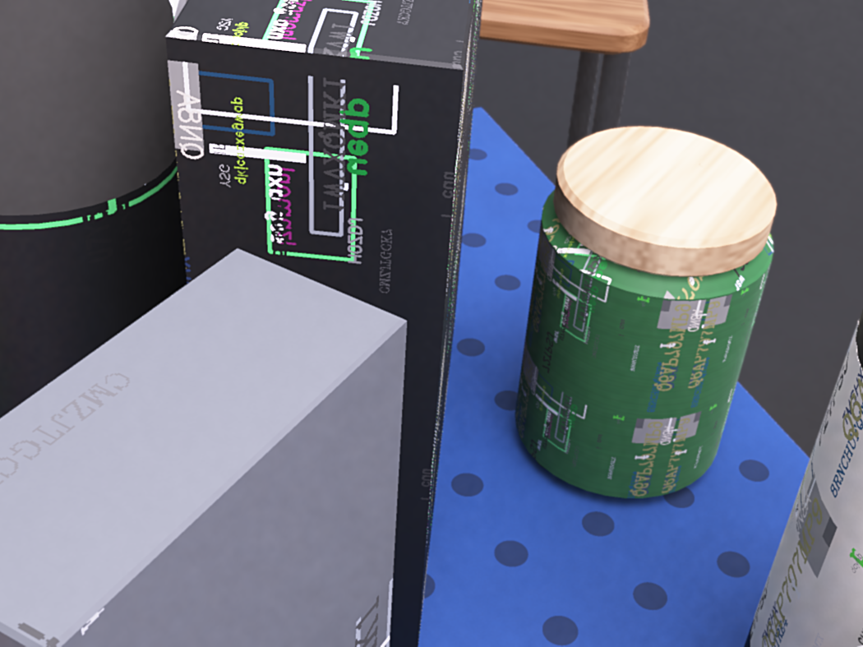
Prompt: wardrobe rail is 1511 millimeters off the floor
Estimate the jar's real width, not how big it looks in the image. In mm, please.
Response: Roughly 78 millimeters

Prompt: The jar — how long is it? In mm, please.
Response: Roughly 136 millimeters

